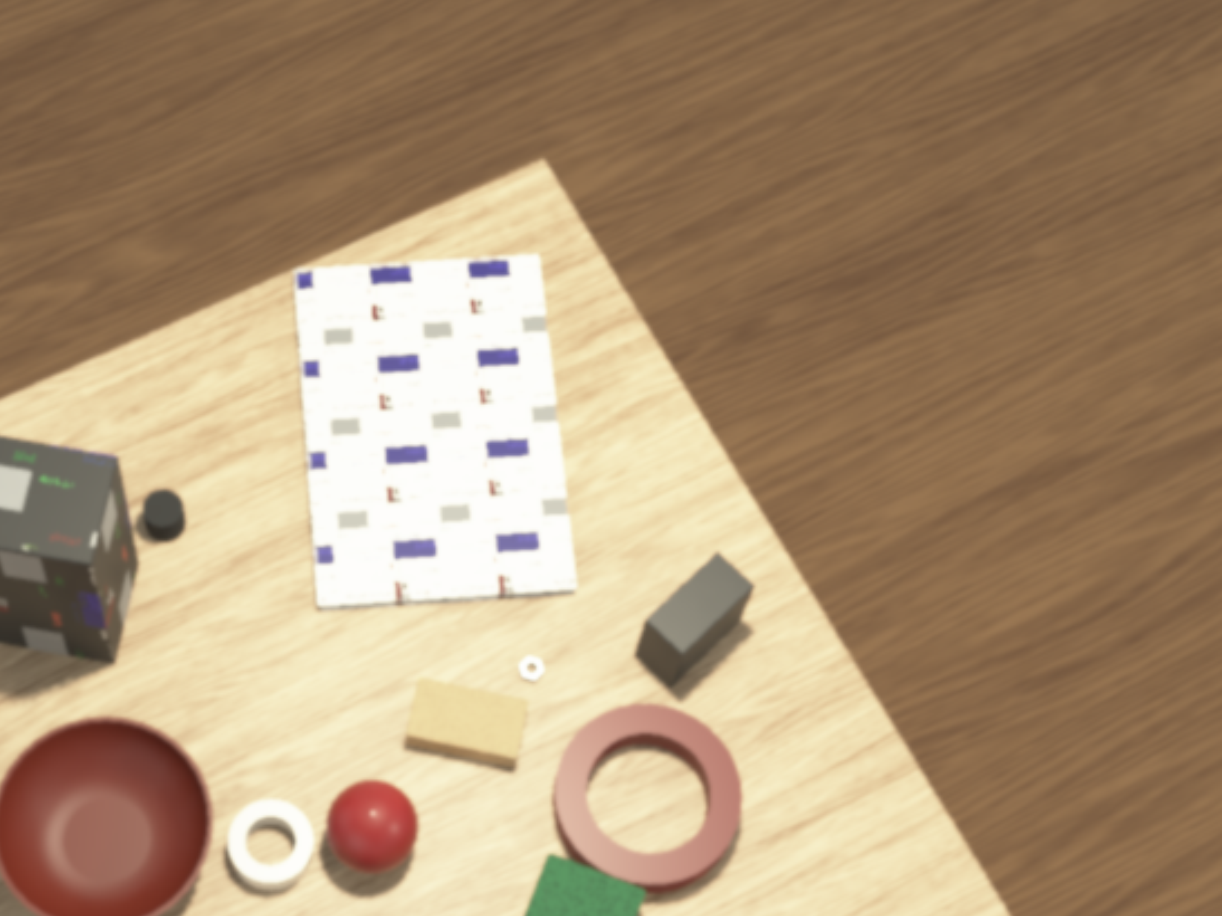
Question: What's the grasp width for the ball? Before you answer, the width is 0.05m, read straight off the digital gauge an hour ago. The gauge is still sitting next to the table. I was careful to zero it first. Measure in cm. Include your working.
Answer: Physical size = 5.0 cm (your figure)
No estimate is needed, so the answer is 5.0 cm.
